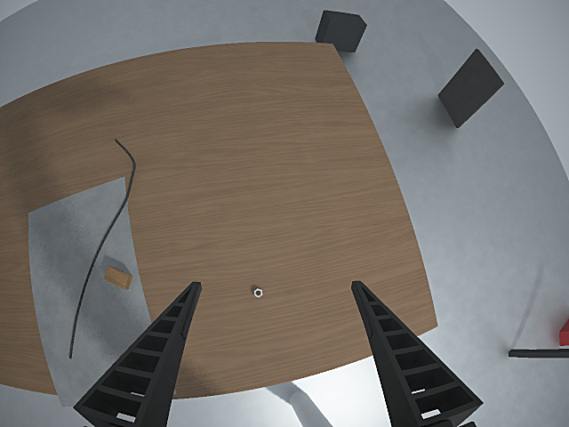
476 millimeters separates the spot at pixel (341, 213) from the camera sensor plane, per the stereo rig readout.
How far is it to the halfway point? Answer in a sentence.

Going by the figure you gave, it's 238 millimeters.

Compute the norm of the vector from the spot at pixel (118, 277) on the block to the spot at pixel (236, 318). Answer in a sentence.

The distance from the spot at pixel (118, 277) on the block to the spot at pixel (236, 318) is 203 millimeters.

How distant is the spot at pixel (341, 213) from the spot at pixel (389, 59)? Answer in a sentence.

Between the spot at pixel (389, 59) and the spot at pixel (341, 213), the distance is 2119 millimeters.

